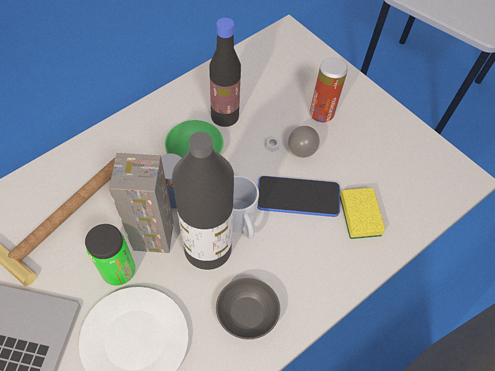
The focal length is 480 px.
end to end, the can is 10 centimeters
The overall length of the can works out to 10 centimeters.
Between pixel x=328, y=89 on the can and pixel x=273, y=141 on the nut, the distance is 11 centimeters.
